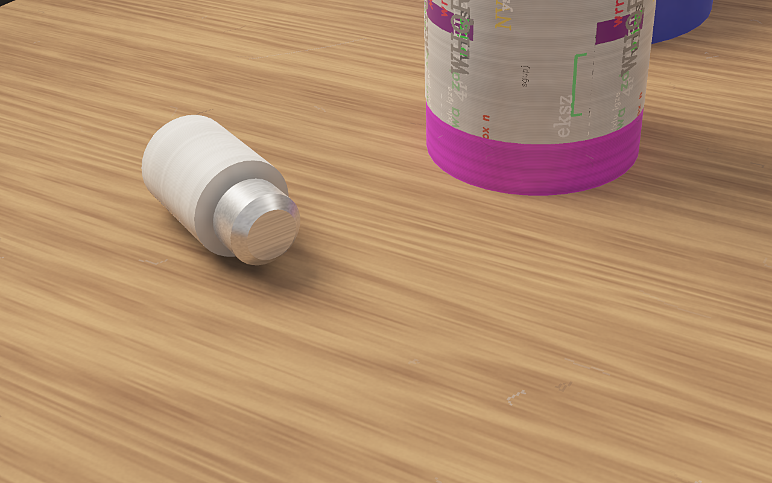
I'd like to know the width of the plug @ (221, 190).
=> Around 2.4 cm.
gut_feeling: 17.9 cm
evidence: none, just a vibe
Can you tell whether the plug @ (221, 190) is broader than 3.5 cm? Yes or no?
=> No.
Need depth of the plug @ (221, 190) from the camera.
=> Around 23.5 cm.
